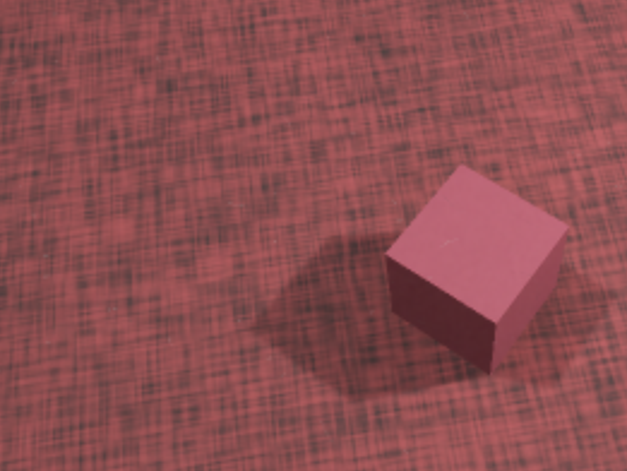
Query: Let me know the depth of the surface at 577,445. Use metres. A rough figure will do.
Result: roughly 0.38 metres
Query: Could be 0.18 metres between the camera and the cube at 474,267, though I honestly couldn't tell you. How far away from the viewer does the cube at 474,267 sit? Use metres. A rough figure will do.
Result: roughly 0.37 metres
